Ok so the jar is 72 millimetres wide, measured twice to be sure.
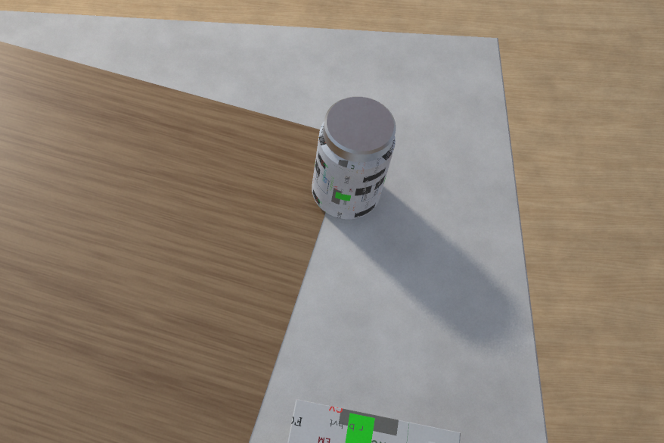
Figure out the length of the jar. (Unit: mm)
132
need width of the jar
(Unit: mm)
72
